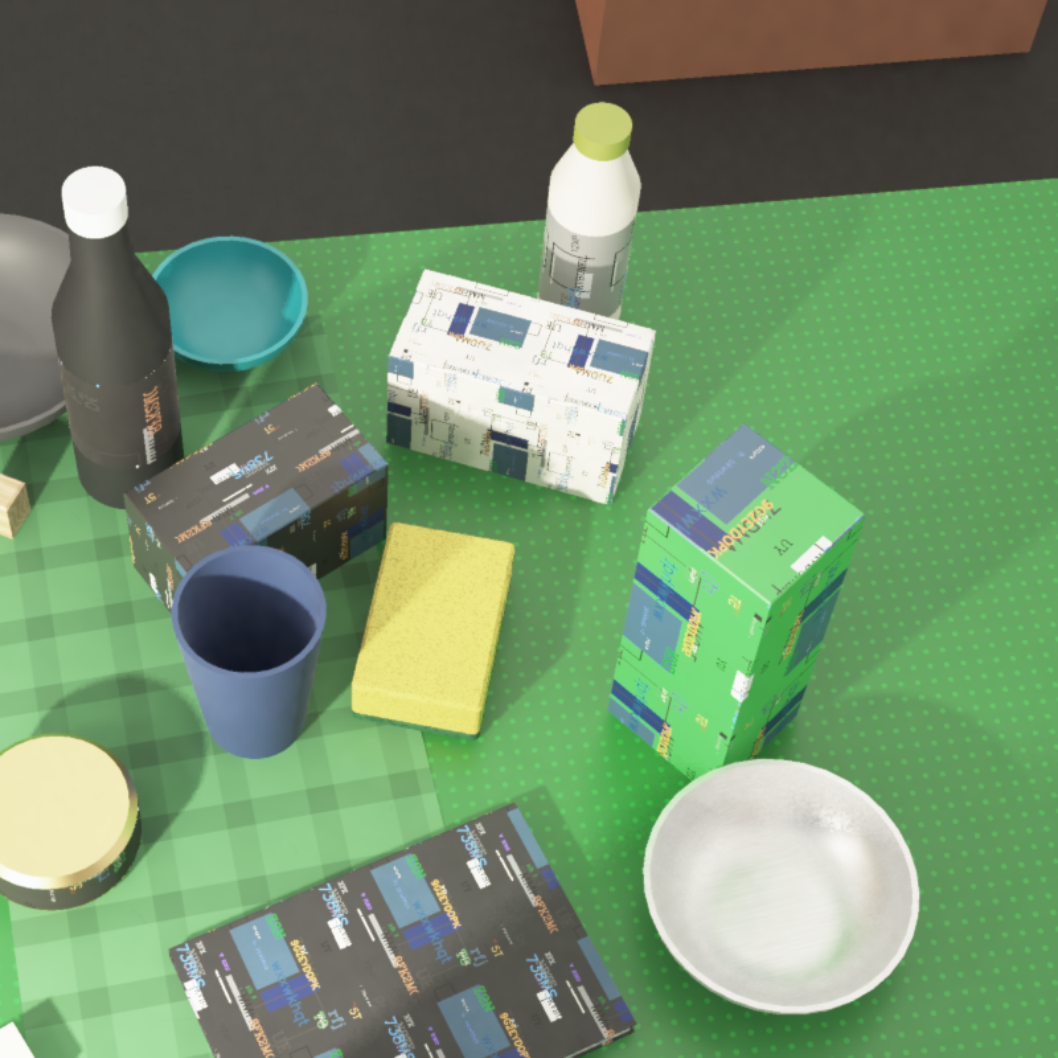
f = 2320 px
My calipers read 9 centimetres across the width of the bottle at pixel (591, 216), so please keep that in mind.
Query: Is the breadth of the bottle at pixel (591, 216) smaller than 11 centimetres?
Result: Yes.
